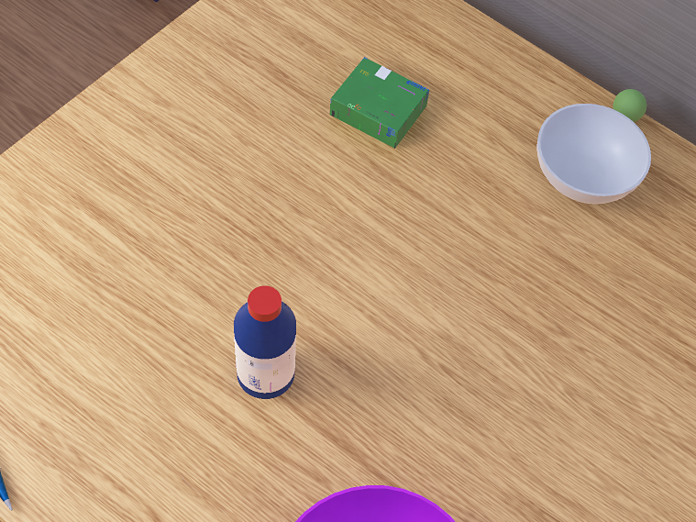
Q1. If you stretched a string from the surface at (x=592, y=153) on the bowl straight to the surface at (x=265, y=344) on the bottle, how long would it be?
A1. 498 mm

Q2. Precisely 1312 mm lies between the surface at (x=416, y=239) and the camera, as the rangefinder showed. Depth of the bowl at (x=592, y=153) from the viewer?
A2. 1389 mm

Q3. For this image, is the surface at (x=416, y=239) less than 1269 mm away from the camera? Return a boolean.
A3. false

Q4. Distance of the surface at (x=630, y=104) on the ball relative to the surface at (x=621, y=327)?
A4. 308 mm

